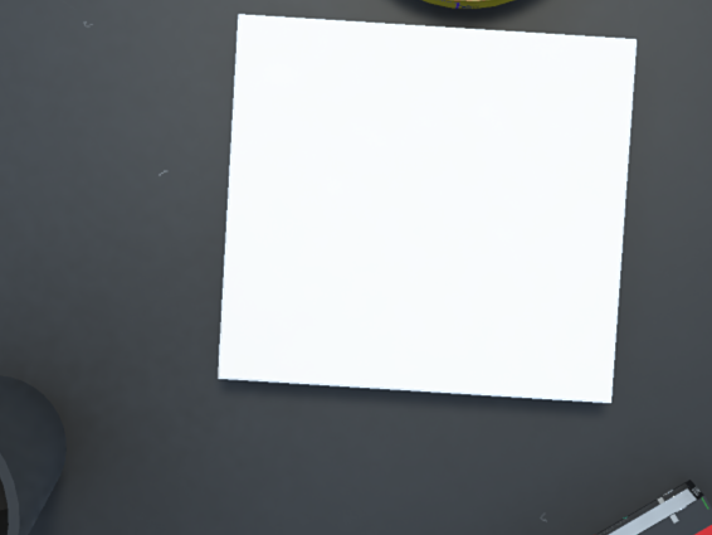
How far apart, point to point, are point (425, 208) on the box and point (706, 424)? 12.5 centimeters.
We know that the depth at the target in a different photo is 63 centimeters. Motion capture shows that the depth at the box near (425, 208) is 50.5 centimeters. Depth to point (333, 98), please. 50.4 centimeters.
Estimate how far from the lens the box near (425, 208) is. 50.5 centimeters.
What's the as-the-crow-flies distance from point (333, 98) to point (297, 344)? 7.9 centimeters.
